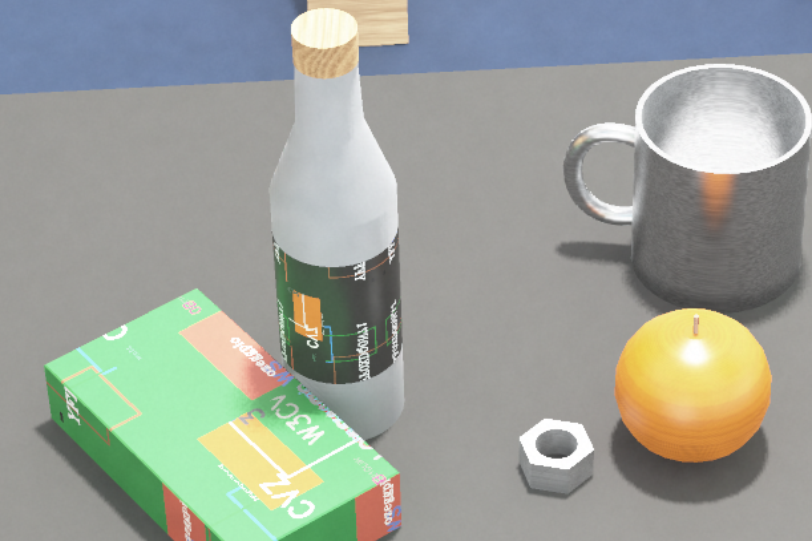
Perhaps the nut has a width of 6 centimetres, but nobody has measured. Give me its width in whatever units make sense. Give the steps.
Distance from the camera: about 149.7 cm
Endpoints: (520, 456), (593, 456)
Size in the image = 593 - 520 = 73 px
Focal length: about 3100 px
Real size = distance from the camera * size in the image / focal length = 149.7 * 73 / 3100 = 3.5 cm
